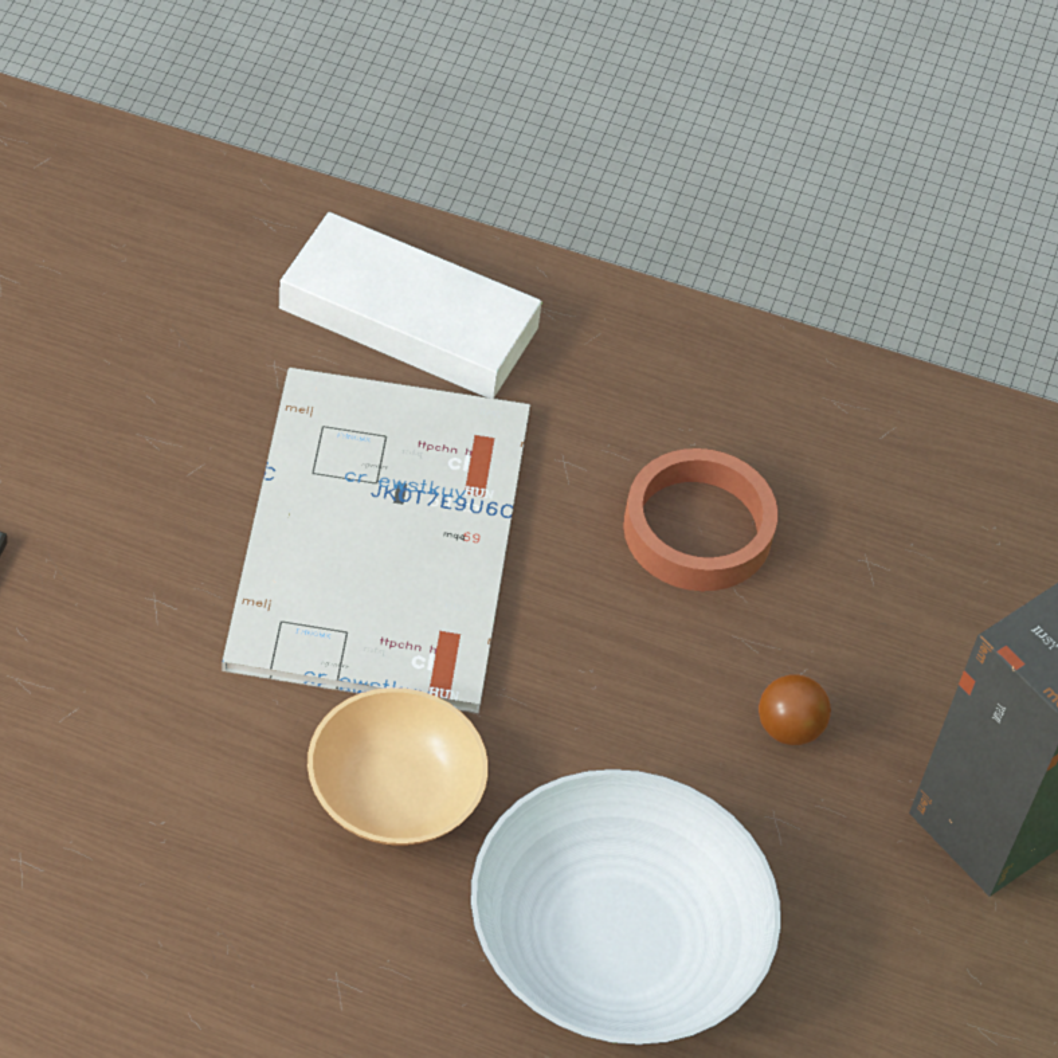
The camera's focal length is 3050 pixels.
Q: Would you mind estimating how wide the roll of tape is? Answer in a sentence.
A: The roll of tape measures 0.09 m across.
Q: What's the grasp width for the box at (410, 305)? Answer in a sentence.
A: In reality, the box at (410, 305) is 0.07 m wide.
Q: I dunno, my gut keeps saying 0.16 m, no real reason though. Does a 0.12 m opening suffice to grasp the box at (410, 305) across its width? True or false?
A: True.
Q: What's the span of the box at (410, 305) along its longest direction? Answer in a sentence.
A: The span of the box at (410, 305) along its longest direction is 0.16 m.
